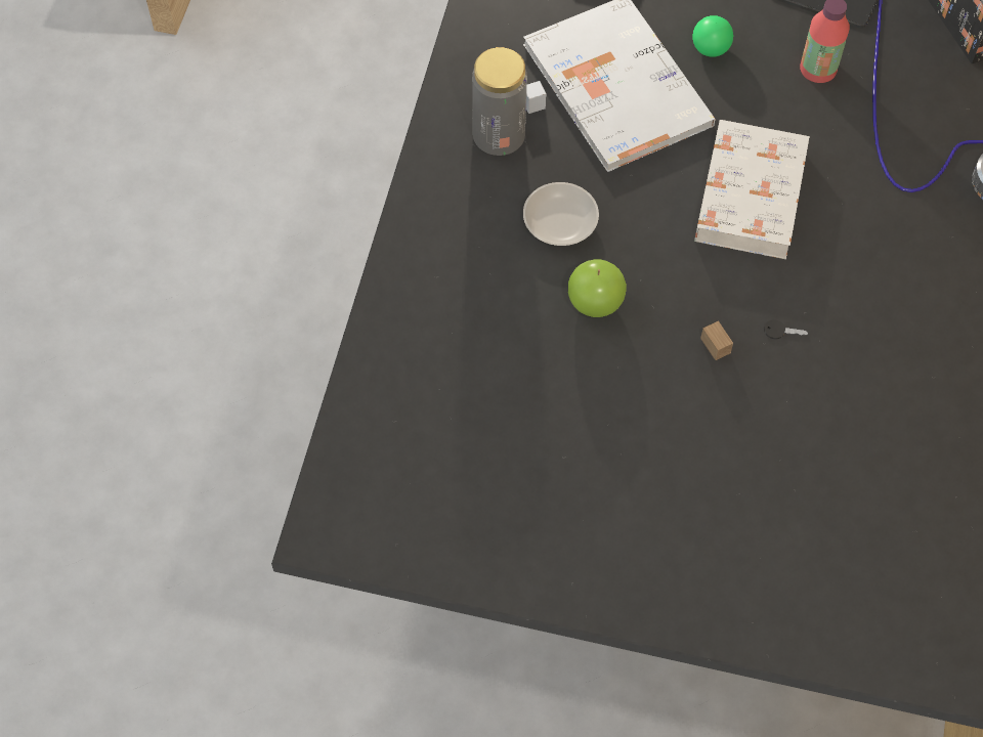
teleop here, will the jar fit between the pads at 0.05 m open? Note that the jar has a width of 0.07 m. nope
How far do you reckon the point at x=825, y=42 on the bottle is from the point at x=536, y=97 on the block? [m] approx. 0.4 m
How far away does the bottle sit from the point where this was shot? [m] approx. 2.33 m
